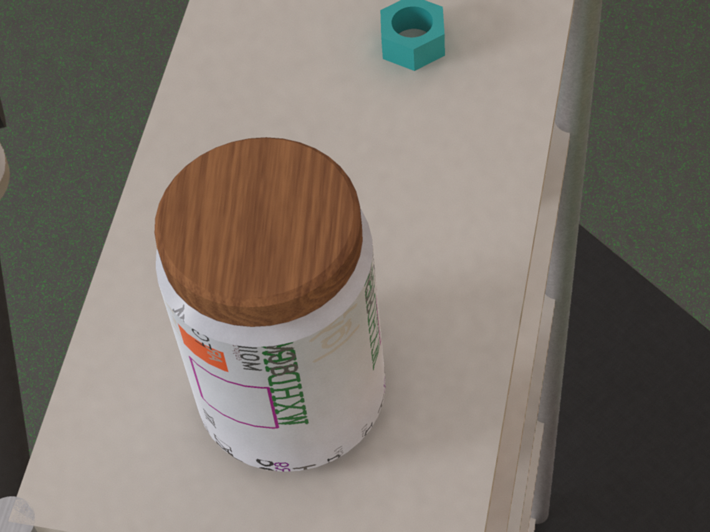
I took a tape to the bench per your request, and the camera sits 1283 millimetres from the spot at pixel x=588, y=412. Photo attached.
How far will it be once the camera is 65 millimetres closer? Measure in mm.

That comes to 1218 millimetres.

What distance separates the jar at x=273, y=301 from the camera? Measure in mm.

Depth: 436 millimetres.

